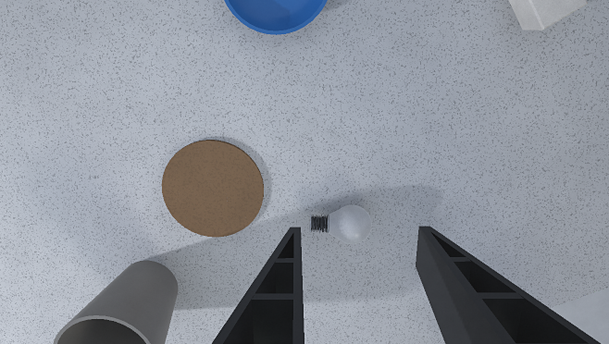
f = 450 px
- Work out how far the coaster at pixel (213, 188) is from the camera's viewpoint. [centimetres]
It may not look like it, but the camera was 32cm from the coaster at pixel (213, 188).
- 32 centimetres
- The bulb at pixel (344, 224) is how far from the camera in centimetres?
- ~30.5 centimetres
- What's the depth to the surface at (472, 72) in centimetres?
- ~29.9 centimetres
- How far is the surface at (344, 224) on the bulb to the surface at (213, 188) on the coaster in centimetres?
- ~9.6 centimetres
